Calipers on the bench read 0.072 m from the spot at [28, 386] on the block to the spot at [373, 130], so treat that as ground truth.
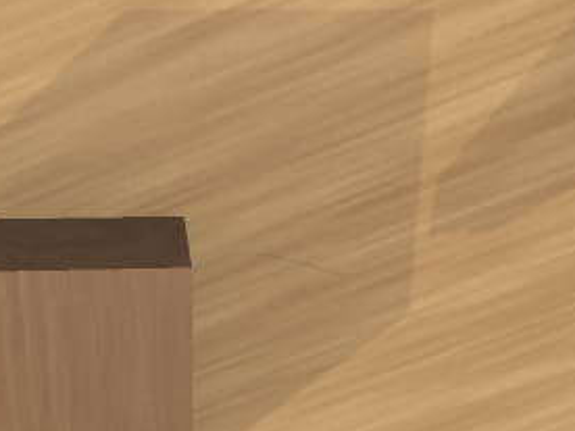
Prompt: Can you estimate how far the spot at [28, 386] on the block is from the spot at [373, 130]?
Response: It comes to 0.072 m.

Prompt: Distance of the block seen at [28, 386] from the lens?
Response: It's 0.143 m away.

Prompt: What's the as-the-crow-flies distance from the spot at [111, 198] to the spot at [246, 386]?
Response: Straight line: 0.044 m.

